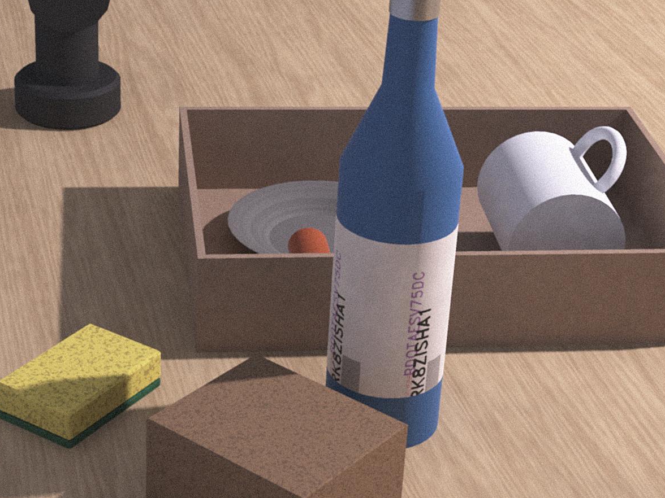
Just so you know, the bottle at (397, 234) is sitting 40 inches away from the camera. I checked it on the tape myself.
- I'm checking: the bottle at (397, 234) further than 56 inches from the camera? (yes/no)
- No.
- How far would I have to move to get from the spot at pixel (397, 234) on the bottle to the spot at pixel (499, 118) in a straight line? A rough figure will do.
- 17 inches.
